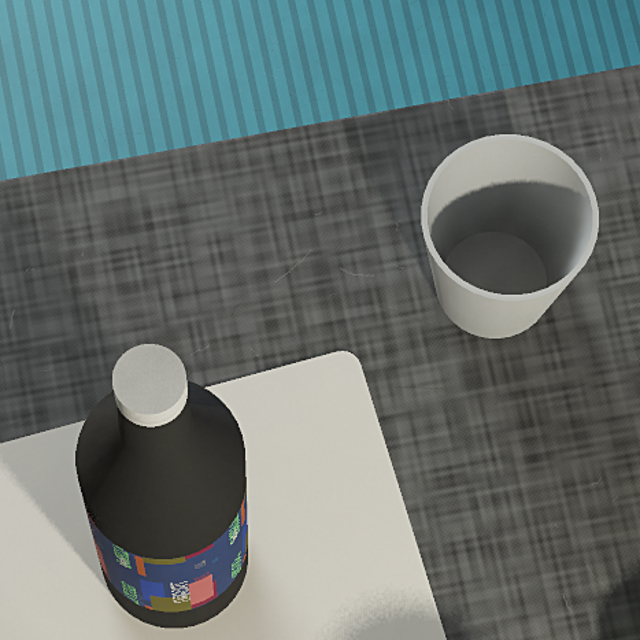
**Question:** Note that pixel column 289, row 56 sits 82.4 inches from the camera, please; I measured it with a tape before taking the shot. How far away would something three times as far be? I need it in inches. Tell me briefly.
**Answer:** That comes to 247.2 inches.

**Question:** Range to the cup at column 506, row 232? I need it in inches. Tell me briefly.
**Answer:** The camera sees the cup at column 506, row 232 at a depth of 54.5 inches.

